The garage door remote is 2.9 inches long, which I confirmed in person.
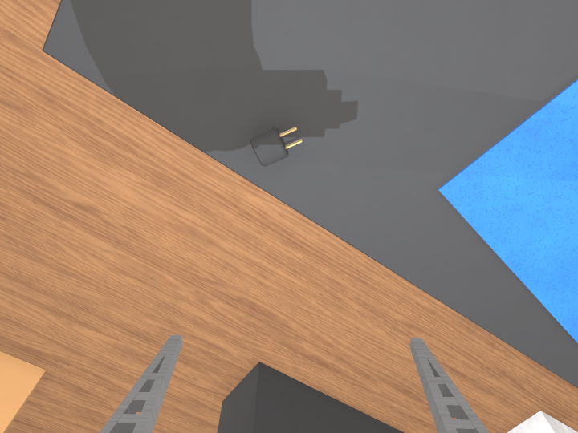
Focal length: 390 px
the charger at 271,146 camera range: 14.1 inches.
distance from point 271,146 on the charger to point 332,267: 35.7 inches.
